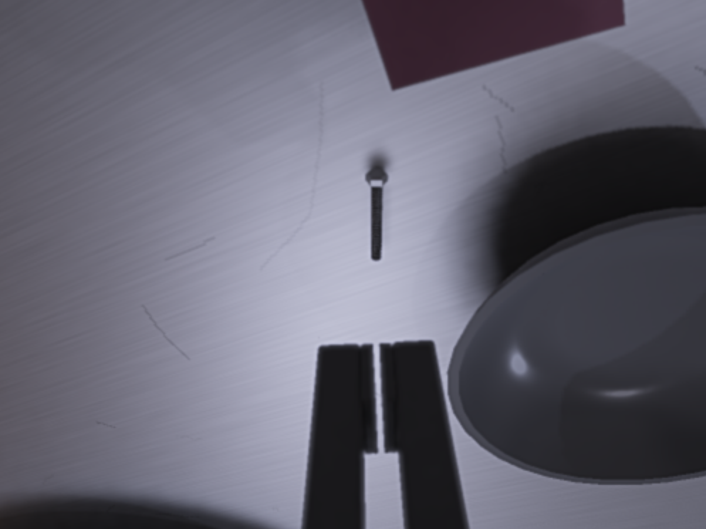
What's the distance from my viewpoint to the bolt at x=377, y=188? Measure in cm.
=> 15 centimetres.
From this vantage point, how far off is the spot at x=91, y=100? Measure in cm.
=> 14.4 centimetres.
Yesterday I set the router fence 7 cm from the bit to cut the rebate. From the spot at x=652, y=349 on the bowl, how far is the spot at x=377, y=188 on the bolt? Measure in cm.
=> 9.7 centimetres.
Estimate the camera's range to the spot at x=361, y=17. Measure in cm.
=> 12.7 centimetres.
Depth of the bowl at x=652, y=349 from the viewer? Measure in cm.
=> 18.1 centimetres.
